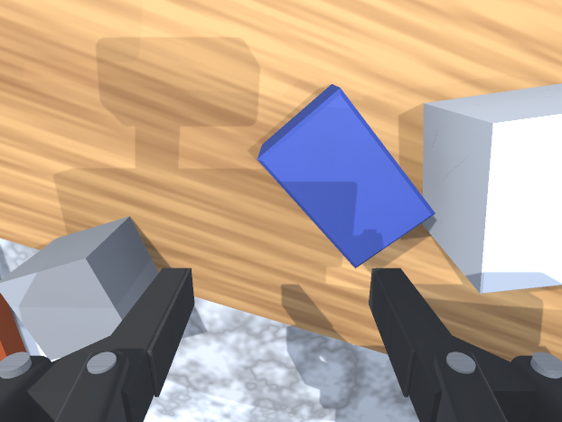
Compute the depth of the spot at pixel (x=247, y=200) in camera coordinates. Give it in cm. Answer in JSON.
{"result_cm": 15.9}
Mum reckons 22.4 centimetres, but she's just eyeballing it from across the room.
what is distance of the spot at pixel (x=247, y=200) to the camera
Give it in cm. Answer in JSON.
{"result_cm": 15.9}
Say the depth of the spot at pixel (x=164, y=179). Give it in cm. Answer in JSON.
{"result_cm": 15.6}
